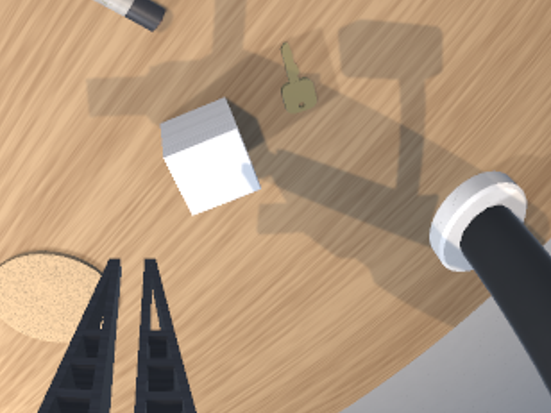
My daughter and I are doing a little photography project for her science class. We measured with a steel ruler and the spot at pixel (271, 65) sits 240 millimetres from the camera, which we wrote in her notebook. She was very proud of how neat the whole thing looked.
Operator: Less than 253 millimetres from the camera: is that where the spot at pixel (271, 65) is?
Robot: yes
